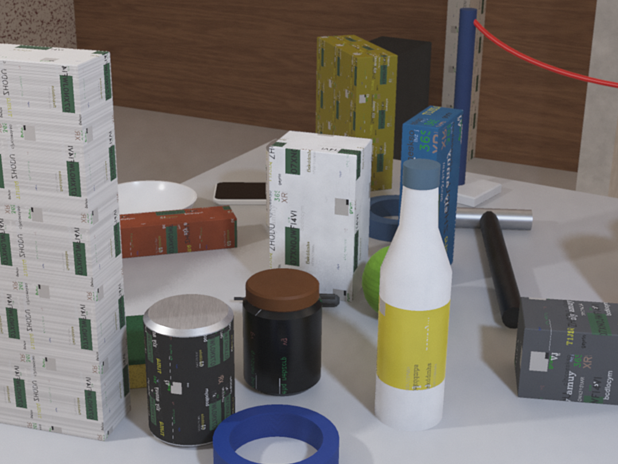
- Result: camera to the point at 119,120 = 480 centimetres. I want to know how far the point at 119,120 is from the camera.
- 480 centimetres
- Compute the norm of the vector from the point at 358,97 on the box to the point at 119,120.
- 349.1 centimetres
